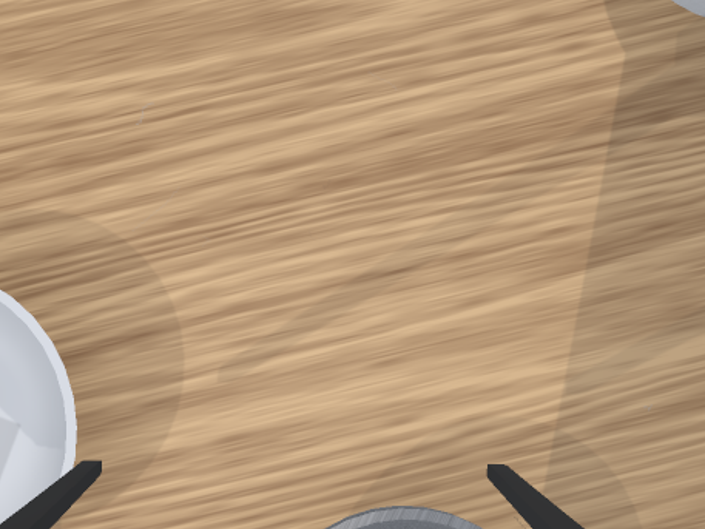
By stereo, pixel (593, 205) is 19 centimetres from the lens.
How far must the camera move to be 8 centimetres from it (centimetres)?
11 centimetres
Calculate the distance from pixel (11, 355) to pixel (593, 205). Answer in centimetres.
20 centimetres
